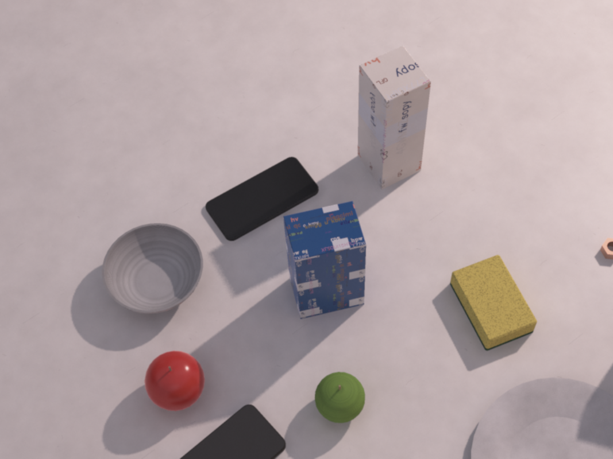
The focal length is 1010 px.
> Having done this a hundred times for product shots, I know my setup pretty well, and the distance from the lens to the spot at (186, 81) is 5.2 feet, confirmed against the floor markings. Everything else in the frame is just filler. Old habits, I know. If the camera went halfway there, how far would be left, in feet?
2.6
